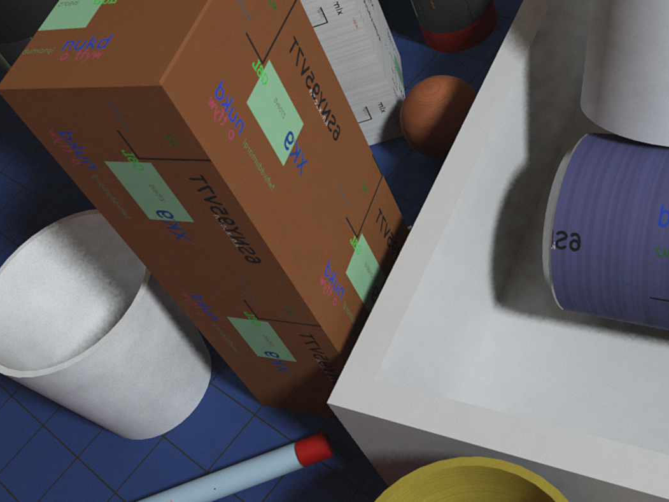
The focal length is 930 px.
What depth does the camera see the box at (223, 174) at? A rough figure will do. 0.28 metres
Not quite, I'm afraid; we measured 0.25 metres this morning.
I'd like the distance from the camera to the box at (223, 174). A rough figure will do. 0.25 metres
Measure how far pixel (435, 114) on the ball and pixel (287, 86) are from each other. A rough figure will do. 0.14 metres
